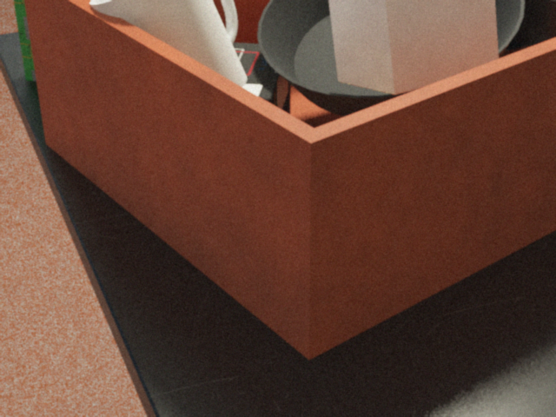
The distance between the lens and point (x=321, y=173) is 24.5 inches.
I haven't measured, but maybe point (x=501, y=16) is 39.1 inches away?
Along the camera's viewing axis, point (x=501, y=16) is 36.1 inches out.
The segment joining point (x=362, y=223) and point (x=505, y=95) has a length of 5.6 inches.
